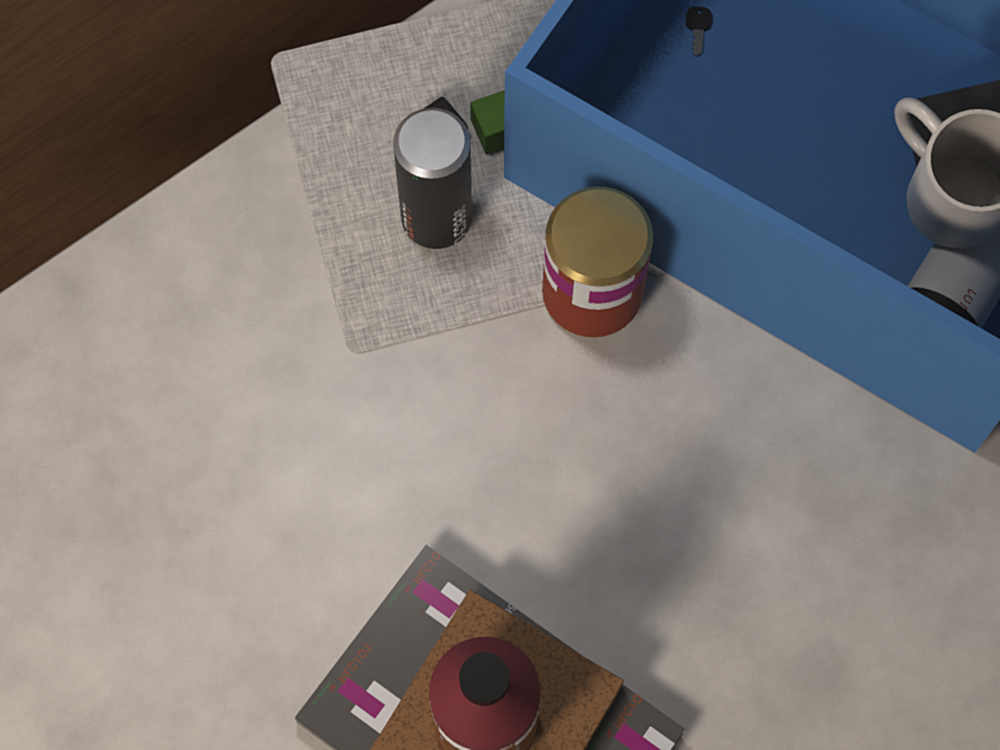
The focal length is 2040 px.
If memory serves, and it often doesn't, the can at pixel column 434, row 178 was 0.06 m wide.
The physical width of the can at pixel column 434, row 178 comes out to 0.05 m.
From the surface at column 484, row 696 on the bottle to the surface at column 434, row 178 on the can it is 0.37 m.
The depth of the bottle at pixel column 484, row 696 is 1.21 m.
